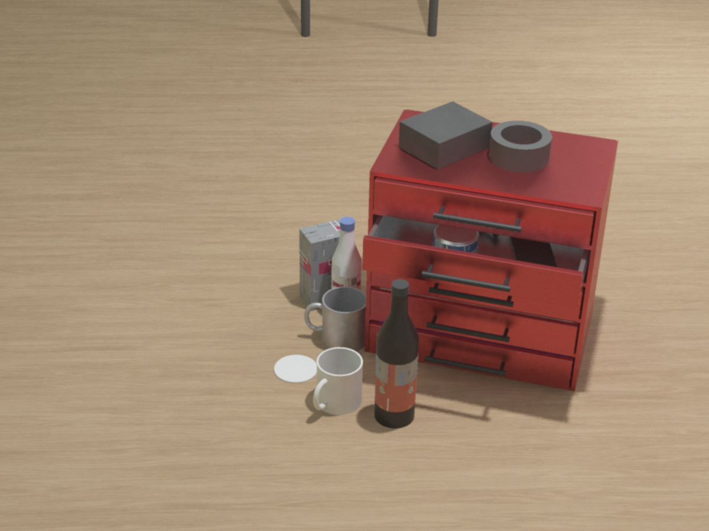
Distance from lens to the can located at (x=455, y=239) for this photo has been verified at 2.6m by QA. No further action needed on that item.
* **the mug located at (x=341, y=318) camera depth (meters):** 2.7
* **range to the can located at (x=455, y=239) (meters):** 2.6
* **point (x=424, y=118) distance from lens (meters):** 2.6
